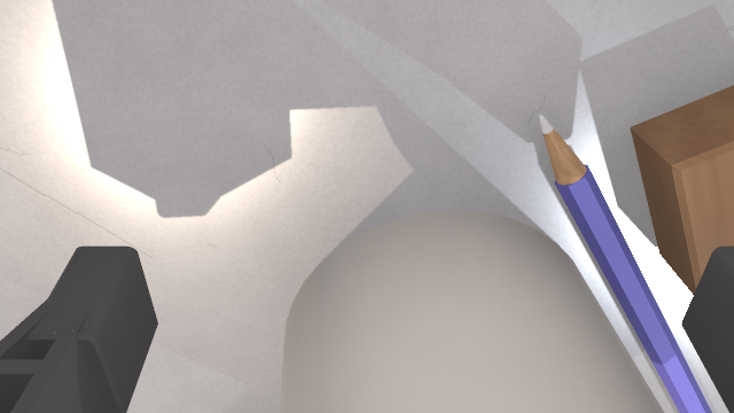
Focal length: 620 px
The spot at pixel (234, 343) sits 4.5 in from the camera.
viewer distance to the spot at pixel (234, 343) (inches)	4.5
